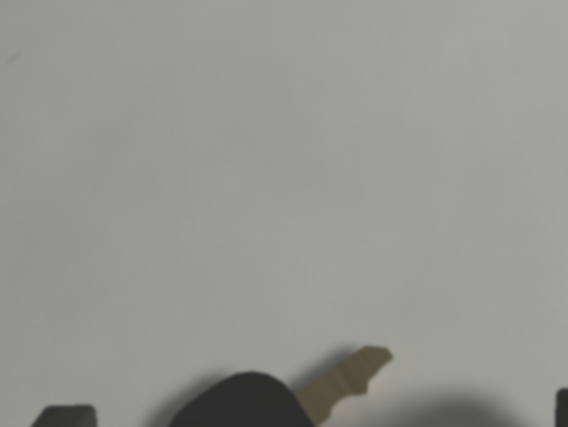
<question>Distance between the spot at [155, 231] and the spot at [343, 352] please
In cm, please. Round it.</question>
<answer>It's about 5 centimetres.</answer>
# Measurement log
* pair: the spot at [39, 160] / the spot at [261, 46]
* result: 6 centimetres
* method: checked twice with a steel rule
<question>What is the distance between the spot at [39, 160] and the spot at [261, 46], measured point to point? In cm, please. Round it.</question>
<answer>6 centimetres, going by the figure you gave.</answer>
